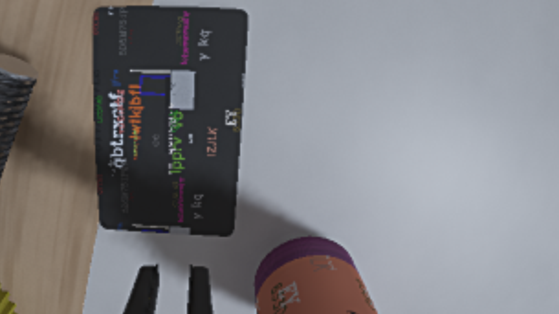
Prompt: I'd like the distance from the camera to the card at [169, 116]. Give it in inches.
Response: The range from the camera to the card at [169, 116] is 5.8 inches.

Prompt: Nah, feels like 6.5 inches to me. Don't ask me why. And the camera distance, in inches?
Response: The depth of the card at [169, 116] is 5.8 inches.

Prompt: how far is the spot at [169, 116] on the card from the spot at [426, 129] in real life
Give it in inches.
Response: The spot at [169, 116] on the card and the spot at [426, 129] are 3.9 inches apart.

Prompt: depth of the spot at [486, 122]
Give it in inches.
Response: The depth of the spot at [486, 122] is 6.5 inches.

